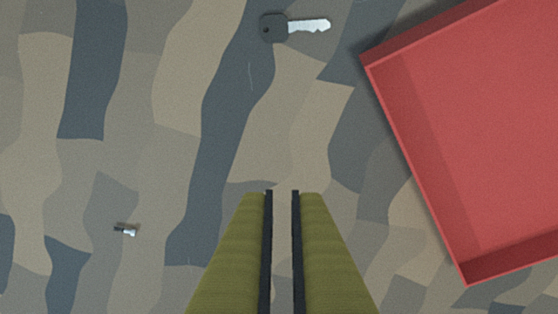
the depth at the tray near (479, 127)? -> 32.5 centimetres
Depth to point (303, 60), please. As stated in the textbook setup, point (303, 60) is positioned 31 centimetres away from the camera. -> 31 centimetres
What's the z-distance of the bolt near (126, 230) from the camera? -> 38.3 centimetres
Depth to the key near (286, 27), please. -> 29.6 centimetres
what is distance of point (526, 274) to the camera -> 40.3 centimetres
